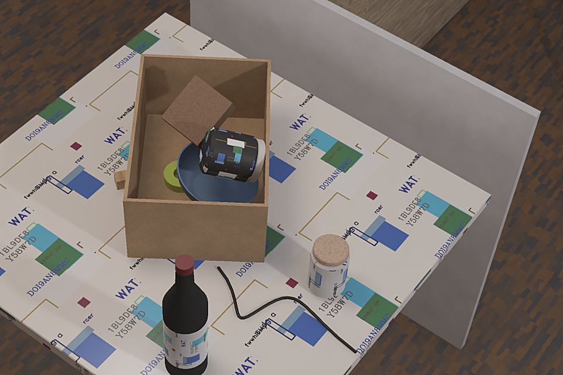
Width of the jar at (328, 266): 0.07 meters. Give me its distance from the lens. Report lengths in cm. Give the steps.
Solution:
Physical size ≈ 7.0 cm (given)
Edges: (310, 263), (347, 269)
Size in the image = √((347 - 310)² + (269 - 263)²) = 37 px
Focal length ≈ 1150 px
Distance from the camera = focal length · physical size / size in the image = 1150 · 7.0 / 37 = 217.6 cm
